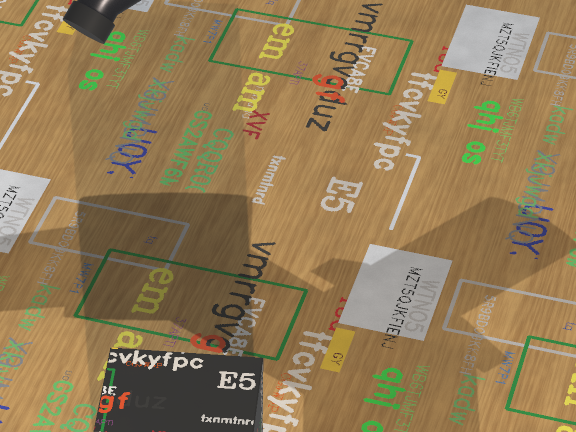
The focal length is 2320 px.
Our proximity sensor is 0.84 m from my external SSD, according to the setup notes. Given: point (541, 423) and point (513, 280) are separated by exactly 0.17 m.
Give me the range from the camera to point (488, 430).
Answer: approximately 1.87 m
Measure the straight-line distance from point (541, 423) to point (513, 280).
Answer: 0.17 m
